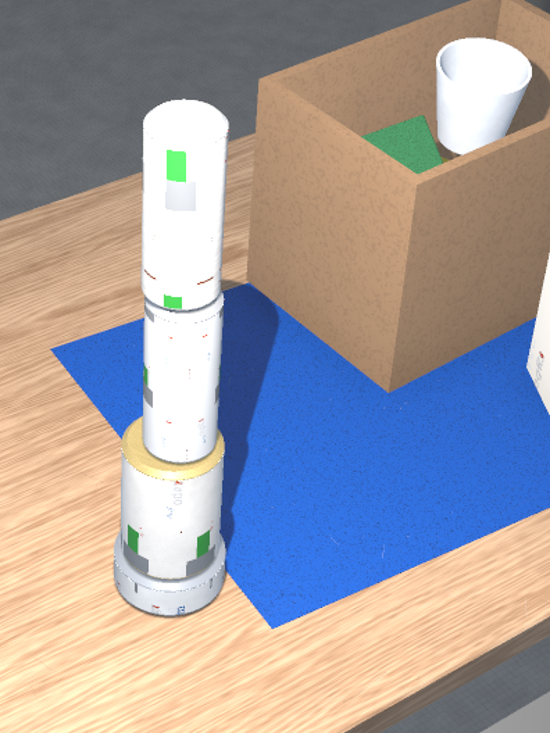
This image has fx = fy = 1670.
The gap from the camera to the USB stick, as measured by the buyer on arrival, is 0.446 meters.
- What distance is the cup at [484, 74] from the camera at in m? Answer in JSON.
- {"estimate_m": 1.523}
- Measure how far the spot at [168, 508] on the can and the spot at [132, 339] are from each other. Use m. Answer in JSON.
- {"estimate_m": 0.347}
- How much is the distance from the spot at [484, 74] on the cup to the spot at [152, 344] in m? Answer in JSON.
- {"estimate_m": 0.553}
